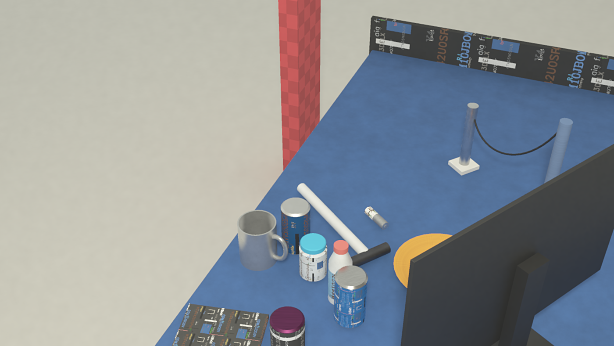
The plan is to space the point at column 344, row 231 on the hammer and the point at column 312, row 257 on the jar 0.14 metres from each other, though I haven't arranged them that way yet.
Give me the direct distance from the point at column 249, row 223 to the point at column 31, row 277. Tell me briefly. Looks like 1.47 metres.
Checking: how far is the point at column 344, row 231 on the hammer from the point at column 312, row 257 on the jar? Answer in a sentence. I'd say 0.17 metres.
